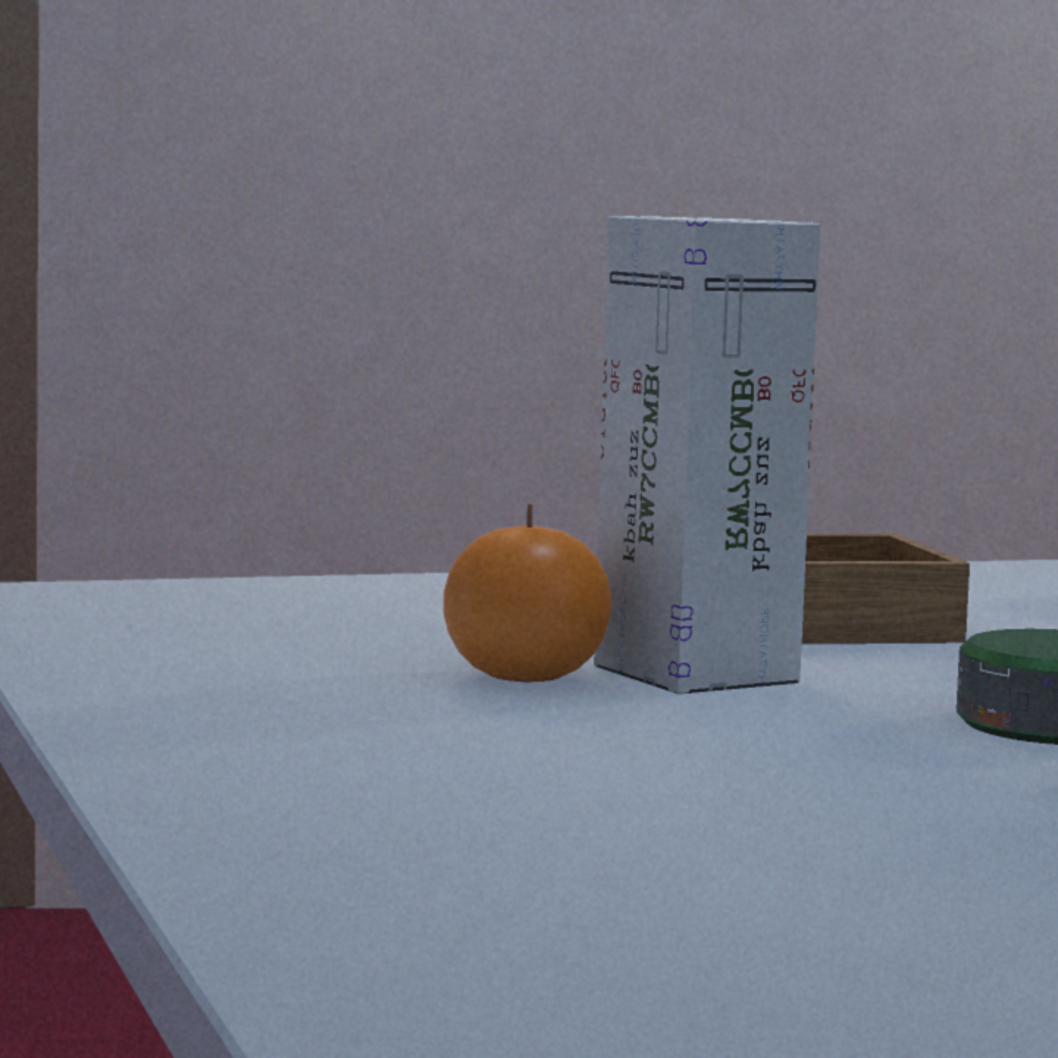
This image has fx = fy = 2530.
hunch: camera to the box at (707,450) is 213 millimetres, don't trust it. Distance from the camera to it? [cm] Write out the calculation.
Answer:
Actual size ≈ 20.6 cm
Edge pixels: (698, 692), (714, 219)
Size in the image = √((714 - 698)² + (692 - 219)²) = 473 px
Depth = focal length × actual size / size in the image = 2530 × 20.6 / 473 = 110.2 cm
